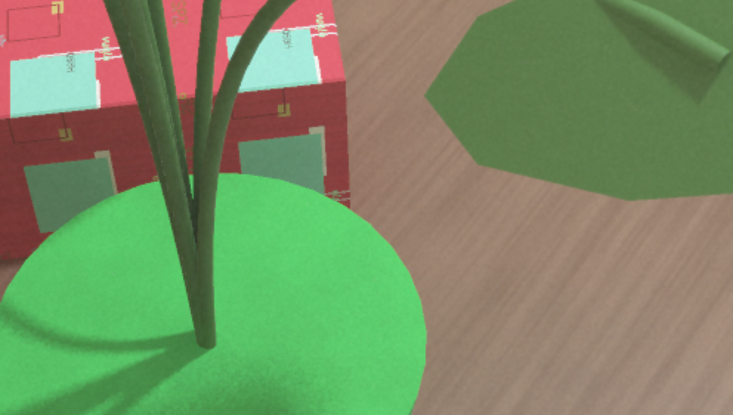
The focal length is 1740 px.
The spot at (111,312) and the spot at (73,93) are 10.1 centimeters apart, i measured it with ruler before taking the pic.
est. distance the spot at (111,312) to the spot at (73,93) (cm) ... 10.1
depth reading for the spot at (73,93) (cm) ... 48
